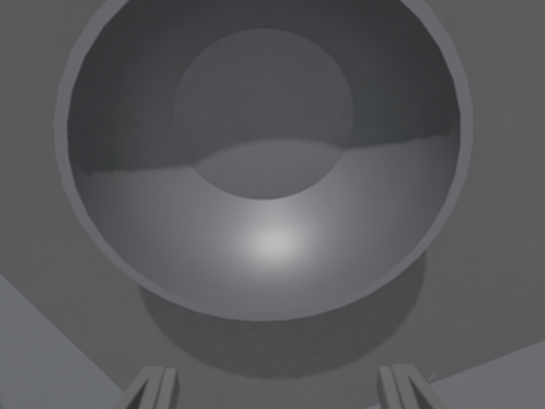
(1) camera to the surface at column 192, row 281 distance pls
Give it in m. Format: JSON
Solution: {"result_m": 0.153}
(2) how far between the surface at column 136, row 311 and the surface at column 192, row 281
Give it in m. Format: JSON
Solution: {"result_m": 0.054}
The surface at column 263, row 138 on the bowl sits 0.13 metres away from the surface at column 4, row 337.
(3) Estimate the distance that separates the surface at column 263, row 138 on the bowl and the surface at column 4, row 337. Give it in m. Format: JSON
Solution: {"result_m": 0.13}
